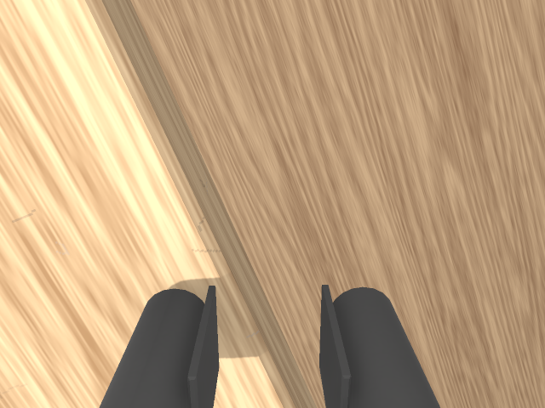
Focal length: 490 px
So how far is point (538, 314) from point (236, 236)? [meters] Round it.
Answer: Approximately 0.92m
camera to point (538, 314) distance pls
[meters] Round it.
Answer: Approximately 0.88m
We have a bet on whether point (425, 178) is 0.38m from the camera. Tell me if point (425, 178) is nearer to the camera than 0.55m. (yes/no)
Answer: No
